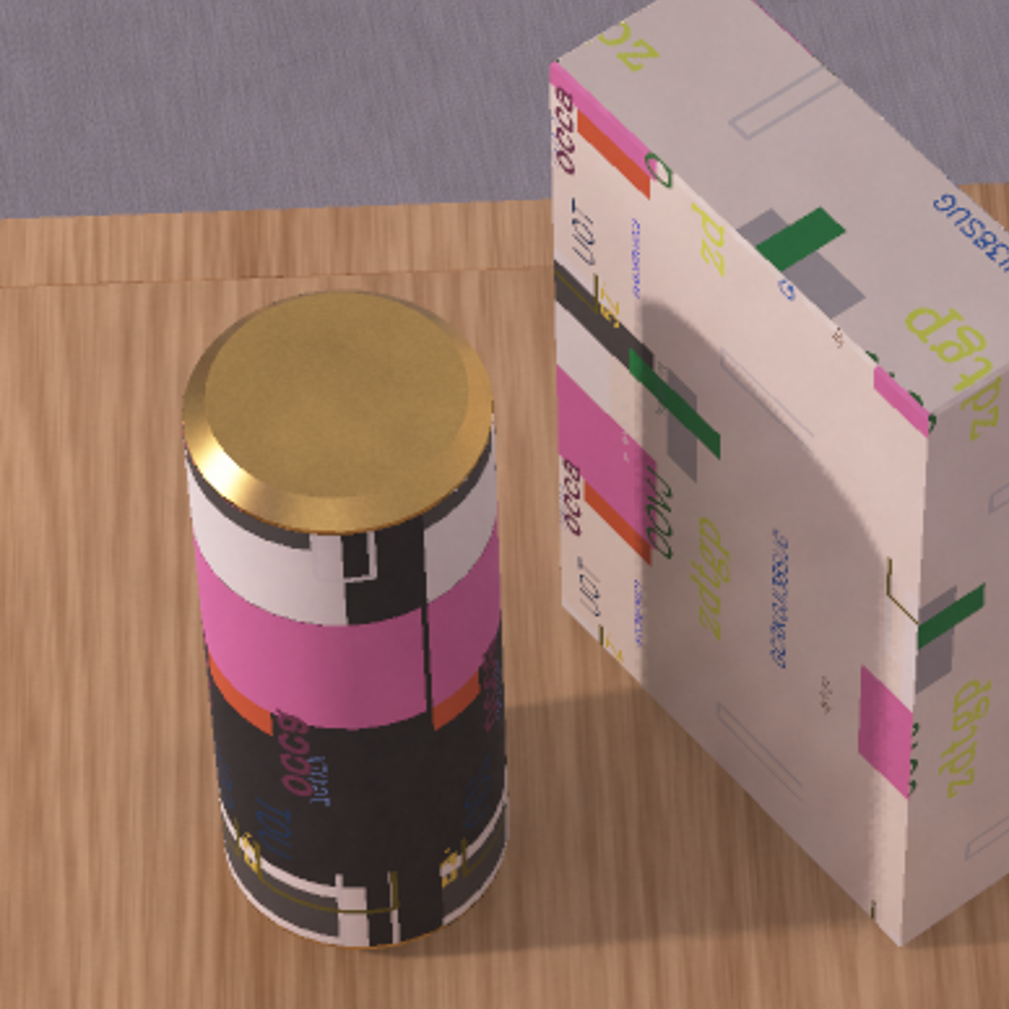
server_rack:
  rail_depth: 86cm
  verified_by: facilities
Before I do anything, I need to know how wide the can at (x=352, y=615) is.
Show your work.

Distance ≈ 106.0 cm
Edge pixels: (203, 626), (499, 611)
Size in pixels = √((499 - 203)² + (626 - 611)²) = 296 px
Focal length ≈ 6040 px
Real size = distance · size in pixels / focal length = 106.0 · 296 / 6040 = 5.2 cm
